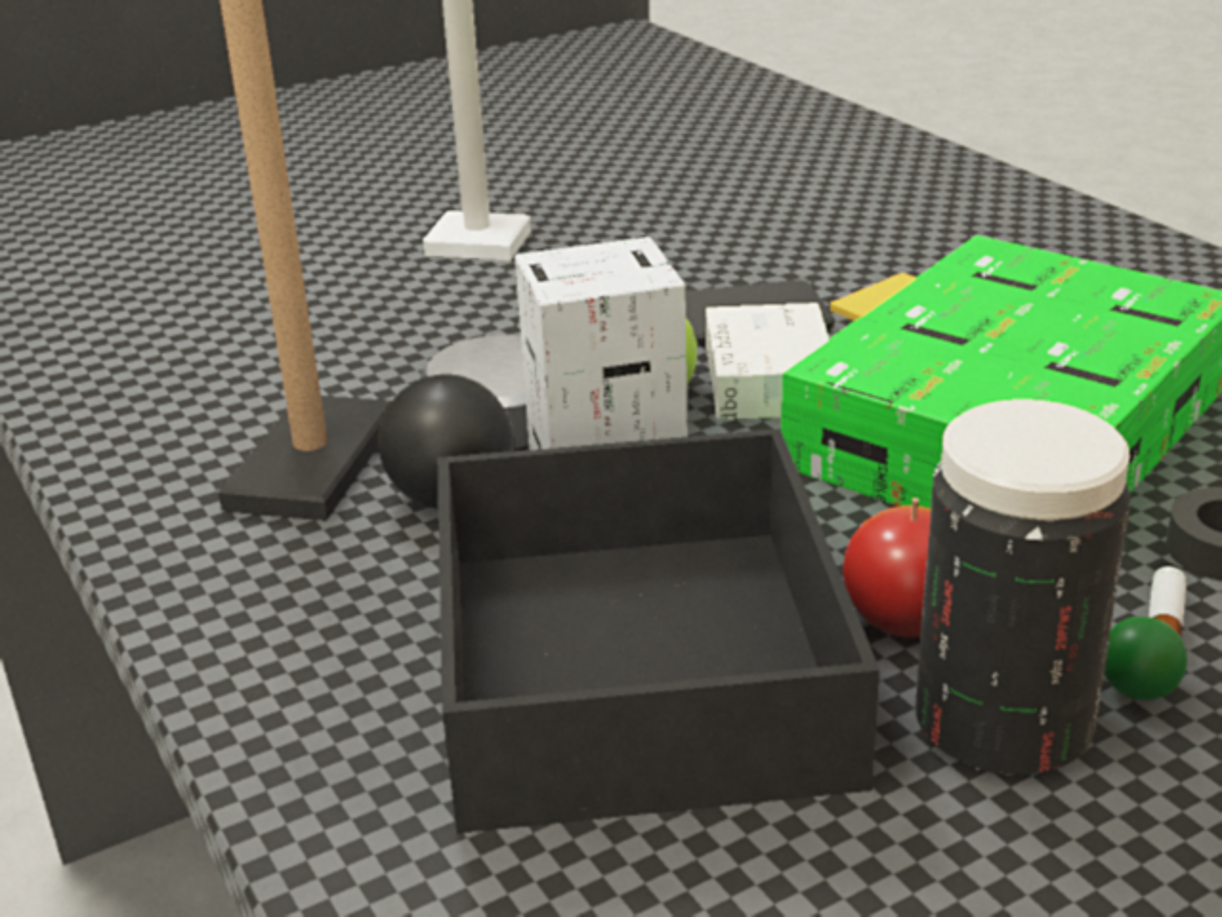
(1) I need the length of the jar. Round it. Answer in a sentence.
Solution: It's 15 centimetres long.
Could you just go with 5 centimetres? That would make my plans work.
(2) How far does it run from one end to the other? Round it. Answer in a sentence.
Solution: I'd put the jar at 15 centimetres.
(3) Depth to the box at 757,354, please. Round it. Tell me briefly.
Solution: 88 centimetres or so.
